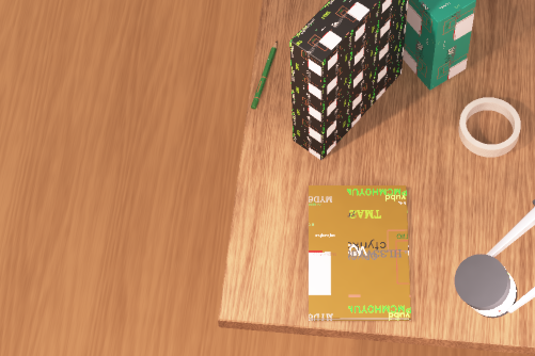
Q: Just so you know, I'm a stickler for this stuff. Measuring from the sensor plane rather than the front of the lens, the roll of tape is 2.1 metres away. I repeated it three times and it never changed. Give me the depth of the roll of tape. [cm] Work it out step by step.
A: Depth ~ 210.0 cm (from the question)
So the depth is 210.0 cm.
